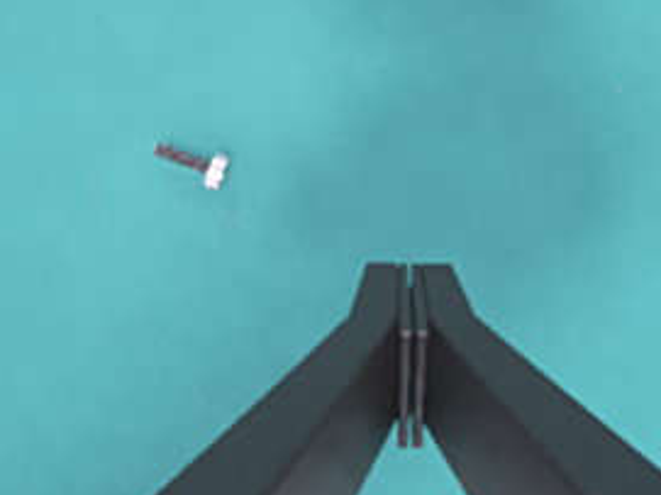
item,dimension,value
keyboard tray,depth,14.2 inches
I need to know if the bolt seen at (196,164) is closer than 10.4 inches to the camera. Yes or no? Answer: yes
